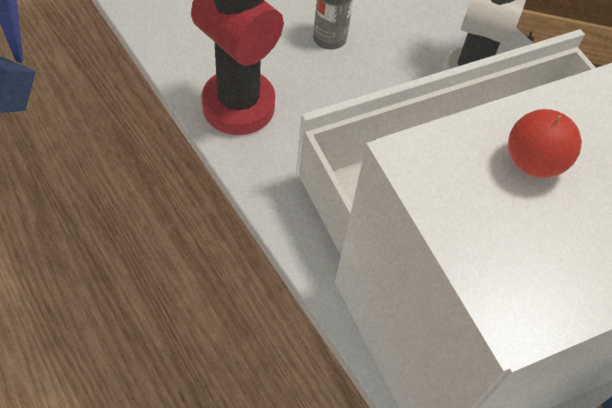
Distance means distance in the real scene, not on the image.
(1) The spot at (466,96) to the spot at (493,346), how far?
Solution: approx. 53.4 centimetres
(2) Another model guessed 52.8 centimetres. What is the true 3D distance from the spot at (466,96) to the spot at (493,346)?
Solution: approx. 53.4 centimetres
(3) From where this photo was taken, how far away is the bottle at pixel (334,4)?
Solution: approx. 115.9 centimetres
